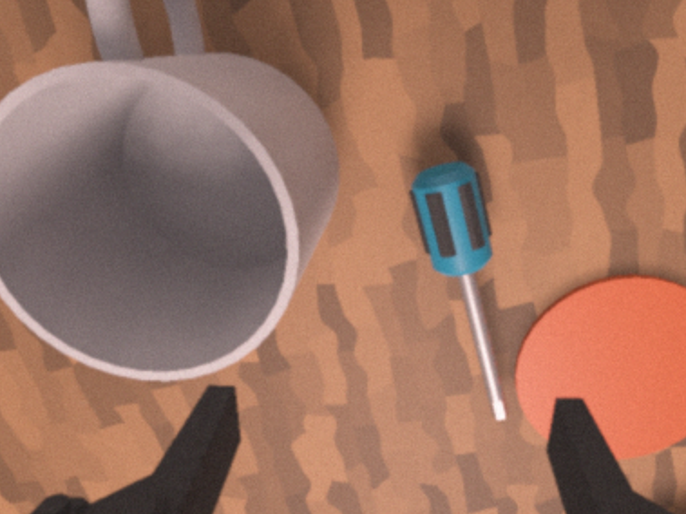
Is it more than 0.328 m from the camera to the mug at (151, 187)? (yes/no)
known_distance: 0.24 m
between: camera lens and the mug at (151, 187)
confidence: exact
No.
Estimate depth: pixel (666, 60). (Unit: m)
~0.2 m.
